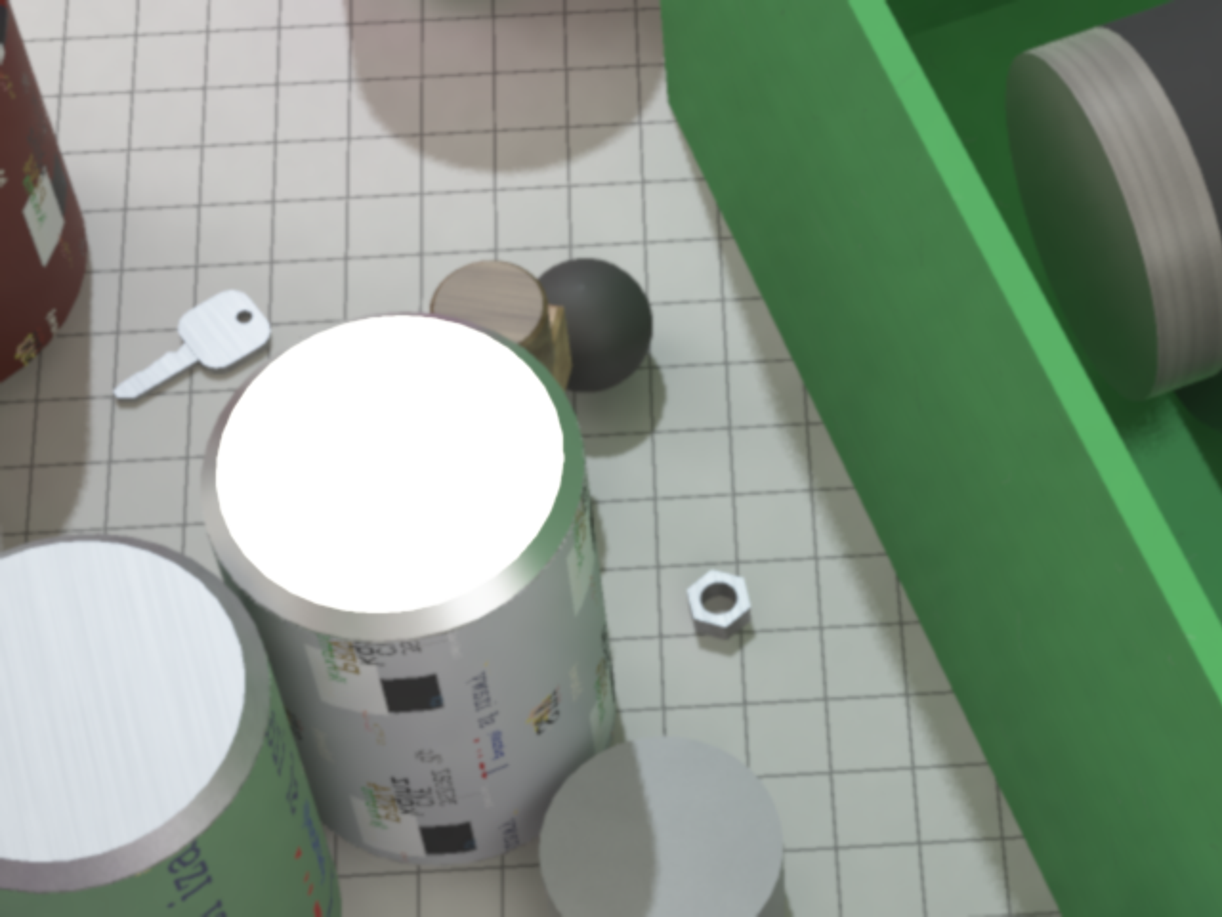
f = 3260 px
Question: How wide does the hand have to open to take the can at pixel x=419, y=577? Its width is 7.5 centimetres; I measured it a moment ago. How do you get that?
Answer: Physical span = 7.5 cm (given)
There's nothing to calculate: the width is 7.5 cm.
